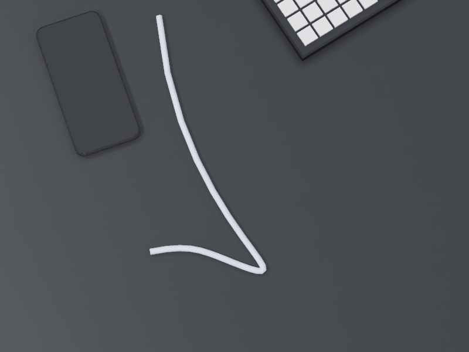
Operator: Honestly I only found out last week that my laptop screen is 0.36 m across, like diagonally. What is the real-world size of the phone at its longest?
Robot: Around 0.15 m, longest side.
